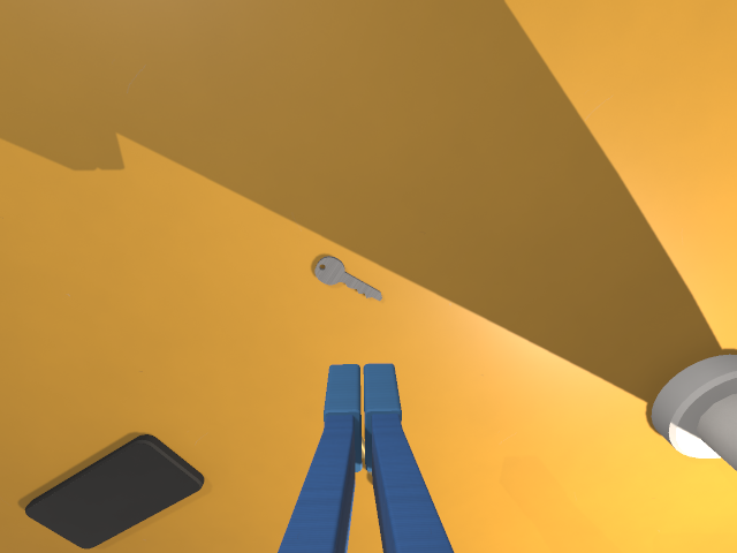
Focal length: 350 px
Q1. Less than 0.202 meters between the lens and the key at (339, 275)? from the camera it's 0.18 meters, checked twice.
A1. Yes

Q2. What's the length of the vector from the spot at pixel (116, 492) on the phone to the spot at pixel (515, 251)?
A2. 0.292 meters

